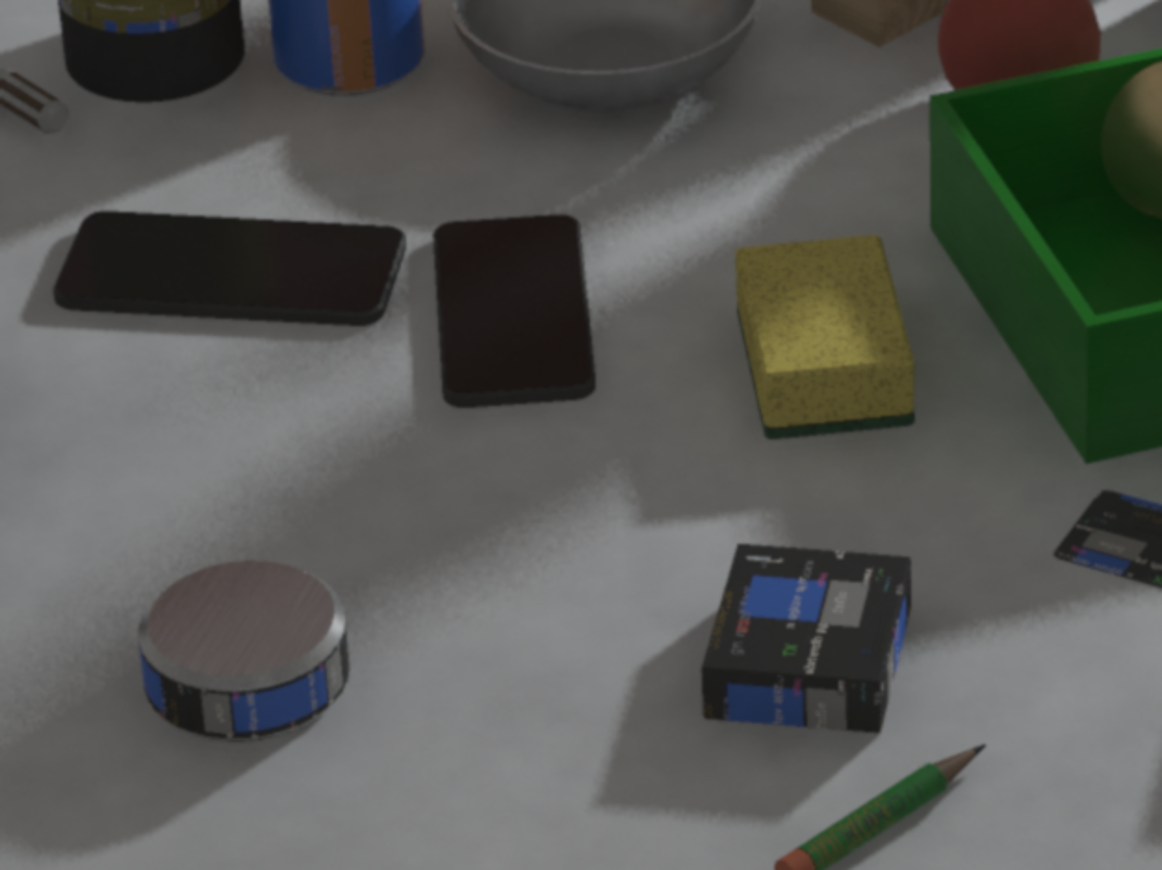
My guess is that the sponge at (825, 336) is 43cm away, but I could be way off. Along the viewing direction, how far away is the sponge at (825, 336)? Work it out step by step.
True size ≈ 7.2 cm
Edge pixels: (744, 344), (905, 328)
Size in the image = √((905 − 744)² + (344 − 328)²) = 162 px
Focal length ≈ 5320 px
Distance from the camera = focal length × true size / size in the image = 5320 × 7.2 / 162 = 236.4 cm
